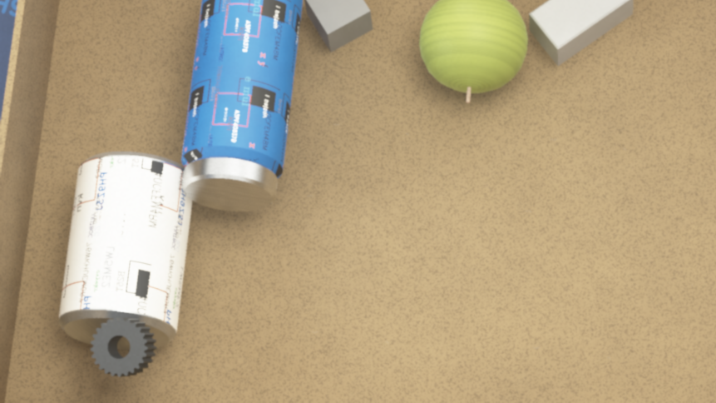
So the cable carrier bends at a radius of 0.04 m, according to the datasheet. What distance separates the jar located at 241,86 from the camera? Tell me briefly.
Depth: 2.3 m.
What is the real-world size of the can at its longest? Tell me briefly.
Around 0.11 m, longest side.
